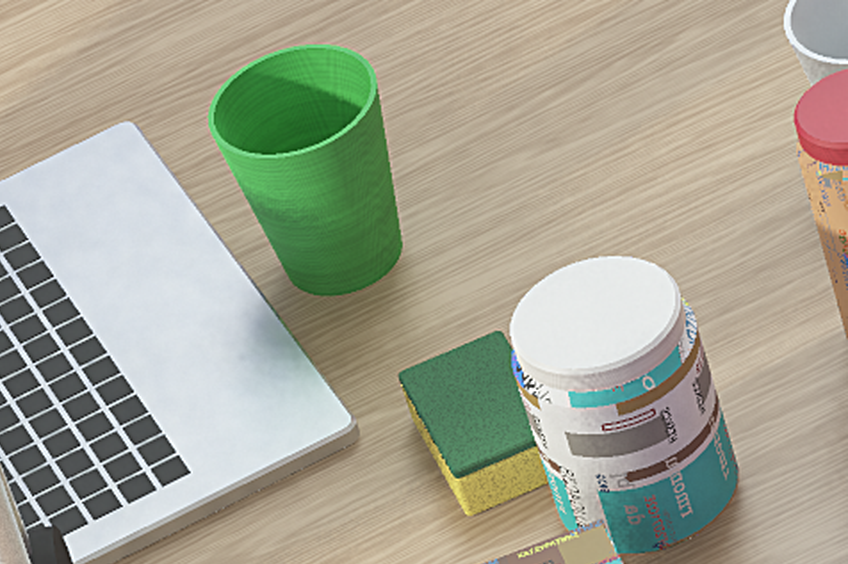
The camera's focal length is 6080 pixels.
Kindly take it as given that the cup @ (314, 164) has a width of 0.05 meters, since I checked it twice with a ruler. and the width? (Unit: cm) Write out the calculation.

True size = 5.0 cm, as given
There's nothing to calculate: the width is 5.0 cm.
